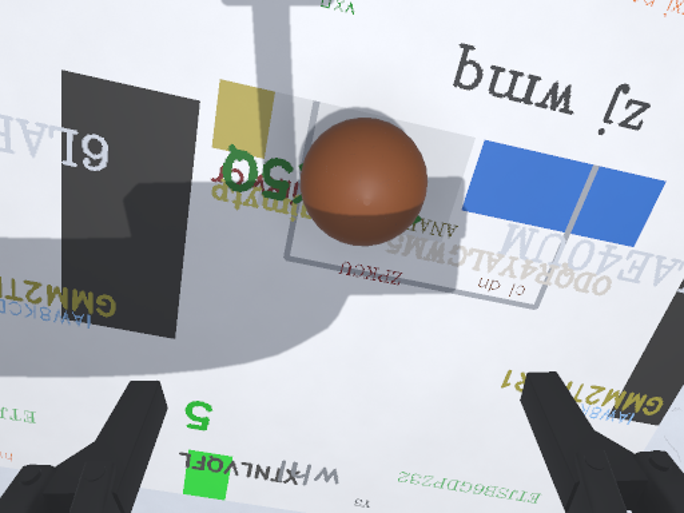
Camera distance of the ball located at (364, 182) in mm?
231

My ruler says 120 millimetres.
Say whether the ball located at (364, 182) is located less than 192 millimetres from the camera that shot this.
Yes.

